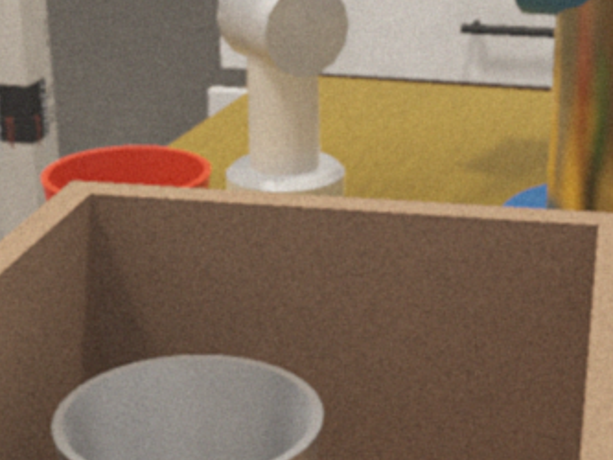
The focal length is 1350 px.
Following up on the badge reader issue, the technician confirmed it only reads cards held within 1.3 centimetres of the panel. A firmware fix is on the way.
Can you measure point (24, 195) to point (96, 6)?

Roughly 287.5 centimetres.

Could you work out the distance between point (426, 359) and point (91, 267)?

They're about 12.4 centimetres apart.

